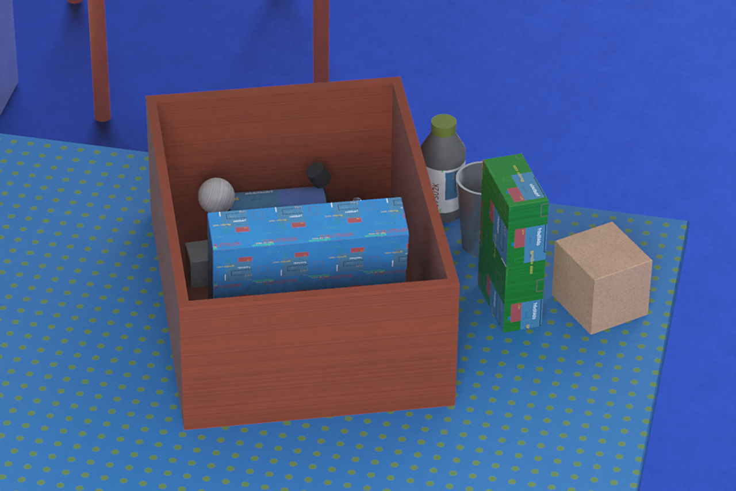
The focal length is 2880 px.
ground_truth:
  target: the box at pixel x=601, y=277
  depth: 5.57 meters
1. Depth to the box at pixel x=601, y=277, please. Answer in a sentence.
The distance from the camera to the box at pixel x=601, y=277 is 5.57 meters.
